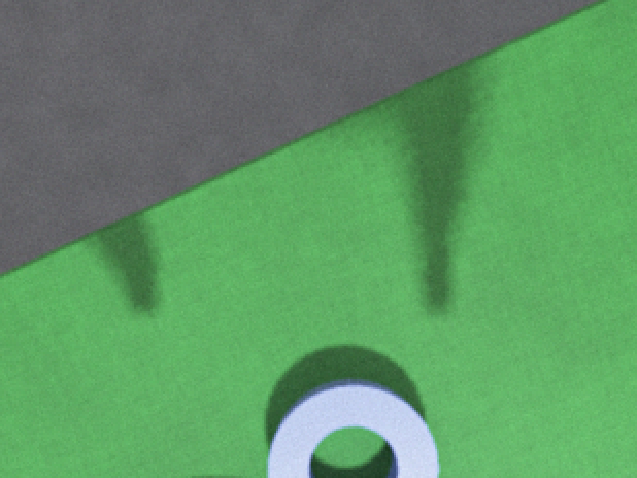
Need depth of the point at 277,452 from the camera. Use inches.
roughly 8.9 inches
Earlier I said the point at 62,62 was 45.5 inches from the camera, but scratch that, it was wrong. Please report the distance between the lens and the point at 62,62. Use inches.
roughly 44 inches
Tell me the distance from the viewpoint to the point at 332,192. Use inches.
roughly 10 inches
